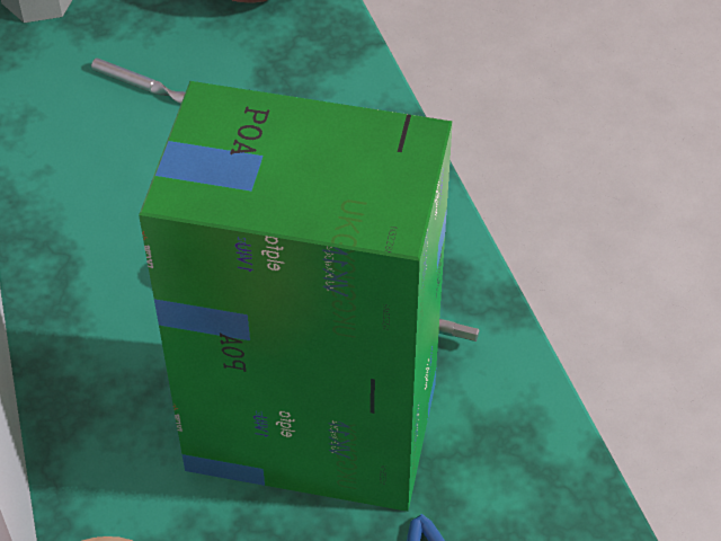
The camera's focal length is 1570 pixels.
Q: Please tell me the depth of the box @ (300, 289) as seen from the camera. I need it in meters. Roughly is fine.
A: About 0.5 m
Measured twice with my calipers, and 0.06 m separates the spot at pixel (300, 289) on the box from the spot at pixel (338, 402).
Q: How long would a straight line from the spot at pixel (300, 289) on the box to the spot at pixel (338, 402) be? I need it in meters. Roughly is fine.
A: 0.06 m
